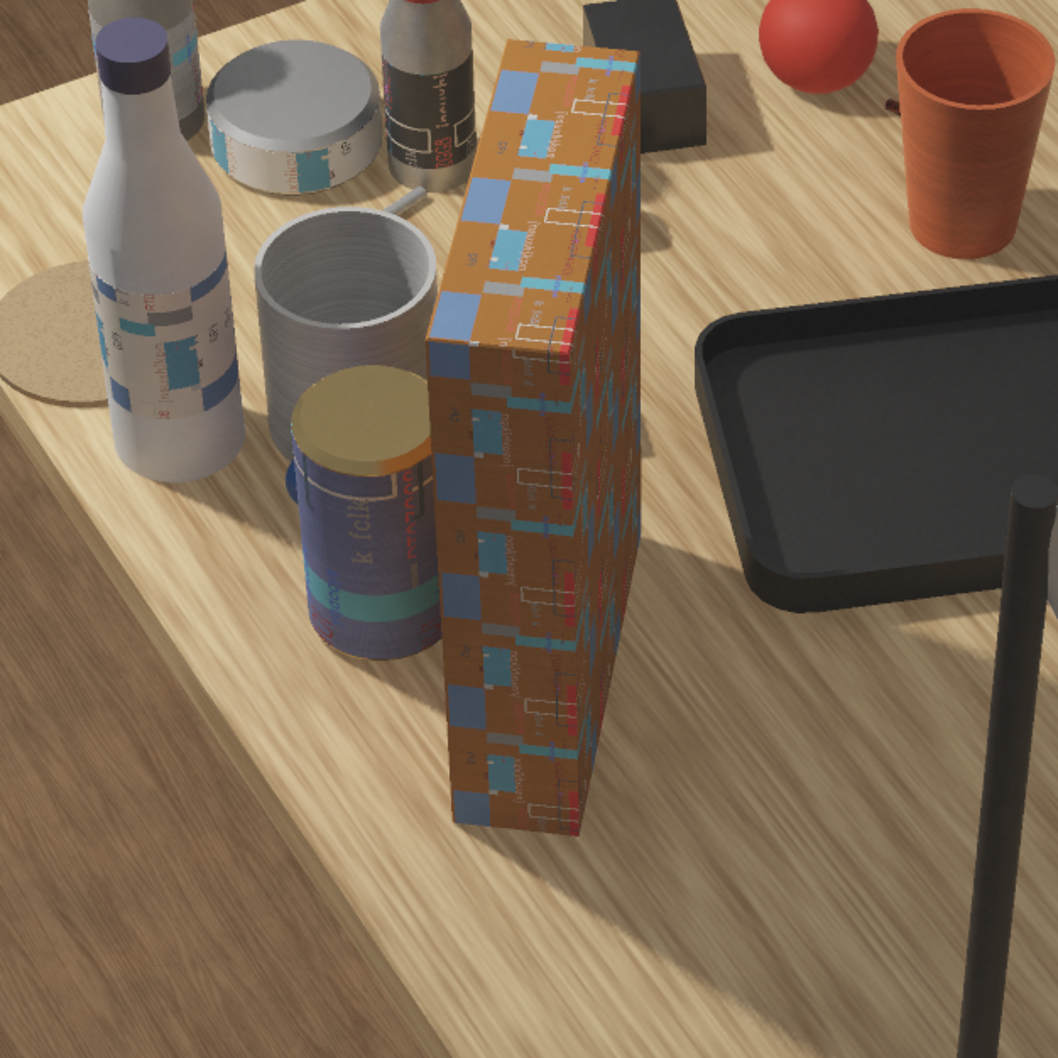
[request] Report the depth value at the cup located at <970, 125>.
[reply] 1.82 m
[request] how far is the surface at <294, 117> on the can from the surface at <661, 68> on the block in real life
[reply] 0.18 m
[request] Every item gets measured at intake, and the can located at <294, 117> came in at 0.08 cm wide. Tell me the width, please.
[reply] 0.08 cm can't be right. It looks like about 0.08 m.
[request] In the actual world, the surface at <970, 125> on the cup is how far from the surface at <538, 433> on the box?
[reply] 0.42 m
